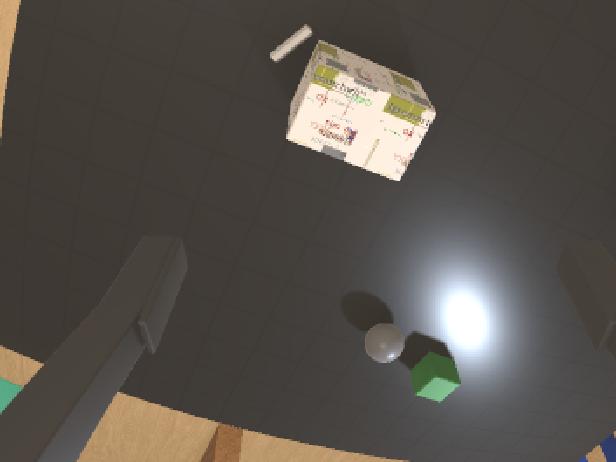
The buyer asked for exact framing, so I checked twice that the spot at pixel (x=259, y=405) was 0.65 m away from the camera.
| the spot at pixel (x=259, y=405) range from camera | 0.65 m |
